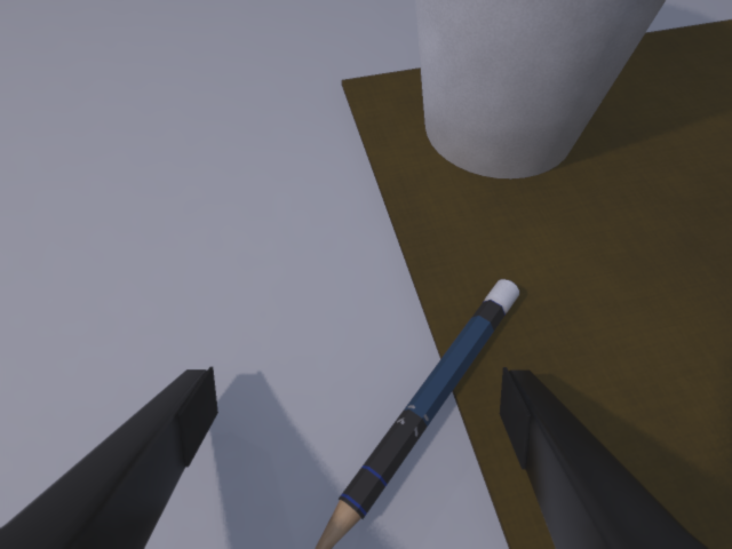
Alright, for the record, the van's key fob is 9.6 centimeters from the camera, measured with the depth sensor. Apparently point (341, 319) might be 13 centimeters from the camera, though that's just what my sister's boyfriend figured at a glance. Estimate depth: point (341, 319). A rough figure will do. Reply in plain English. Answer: The depth of point (341, 319) is 17 centimeters.
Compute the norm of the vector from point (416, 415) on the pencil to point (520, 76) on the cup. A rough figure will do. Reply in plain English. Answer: A straight line from point (416, 415) on the pencil to point (520, 76) on the cup would be 11 centimeters long.
